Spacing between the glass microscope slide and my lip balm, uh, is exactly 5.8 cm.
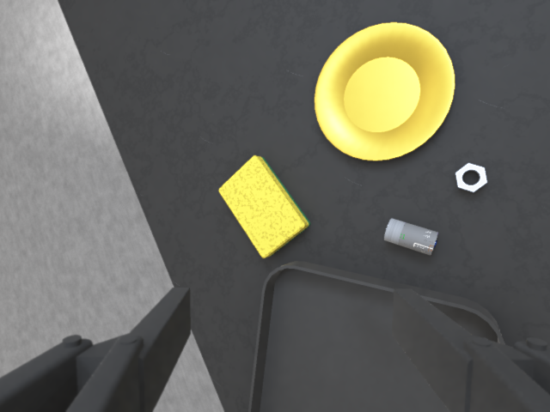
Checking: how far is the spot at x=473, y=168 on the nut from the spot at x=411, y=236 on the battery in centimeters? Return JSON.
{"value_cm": 9.2}
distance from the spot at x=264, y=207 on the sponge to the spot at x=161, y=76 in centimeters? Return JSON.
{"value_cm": 28.1}
